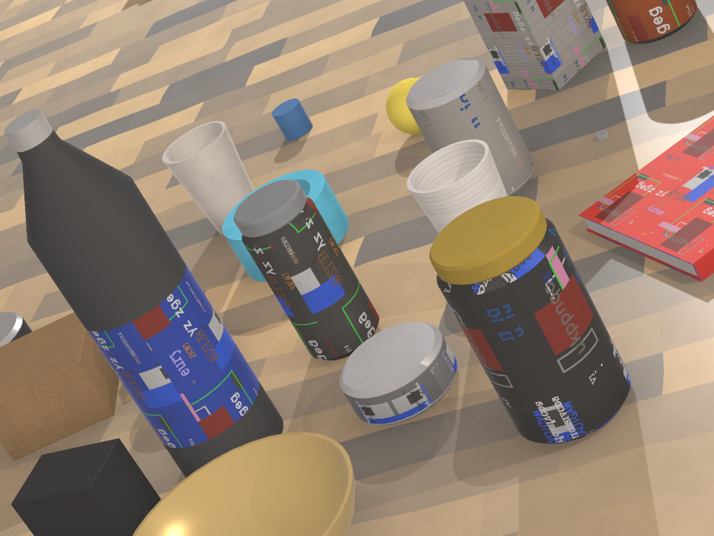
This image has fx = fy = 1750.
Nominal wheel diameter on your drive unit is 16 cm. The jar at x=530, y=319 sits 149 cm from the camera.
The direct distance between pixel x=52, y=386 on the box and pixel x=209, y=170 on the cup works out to 38 cm.
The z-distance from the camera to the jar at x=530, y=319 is 149 cm.
